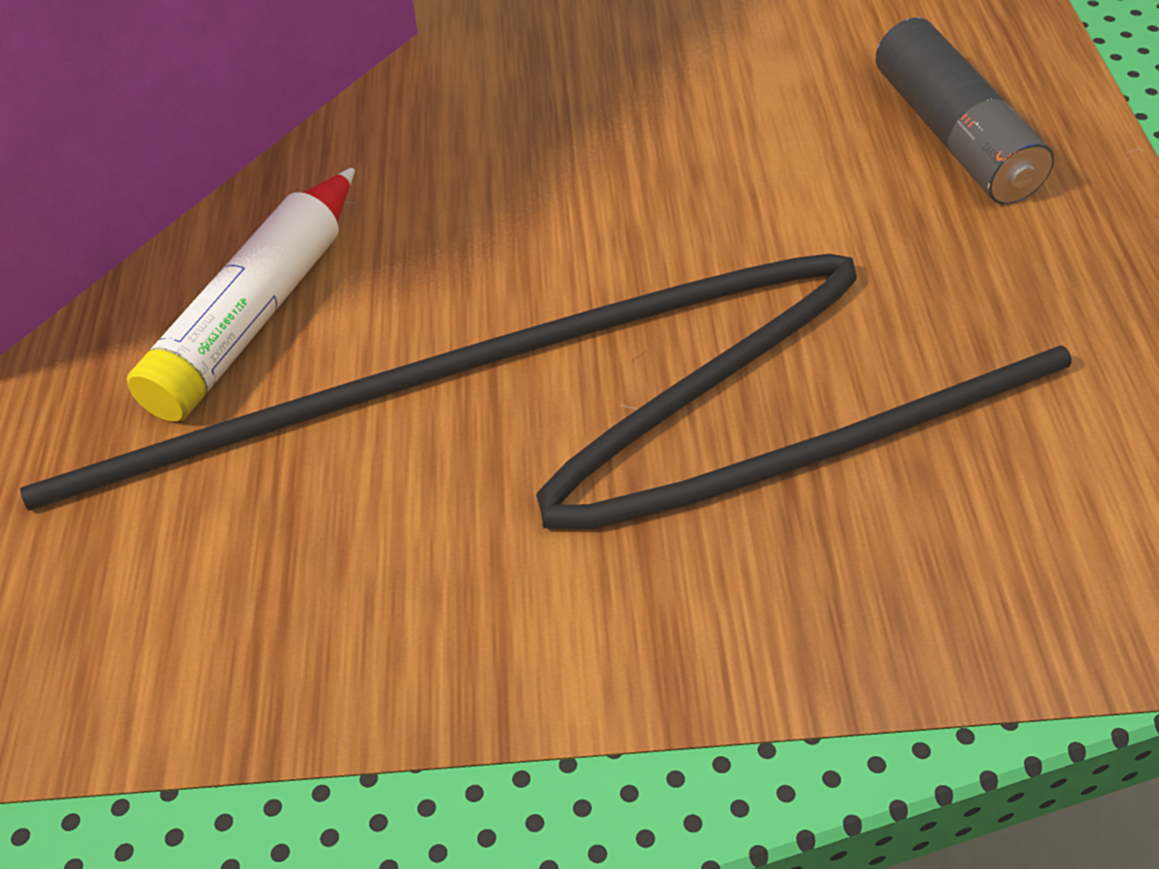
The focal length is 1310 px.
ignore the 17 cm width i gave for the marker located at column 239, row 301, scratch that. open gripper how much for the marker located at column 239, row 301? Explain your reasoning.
Depth ≈ 35.3 cm
Endpoints: (224, 266), (274, 311)
Size in pixels = sqrt((274 - 224)^2 + (311 - 266)^2) = 67 px
True size = depth * size in pixels / focal length = 35.3 * 67 / 1310 = 1.8 cm
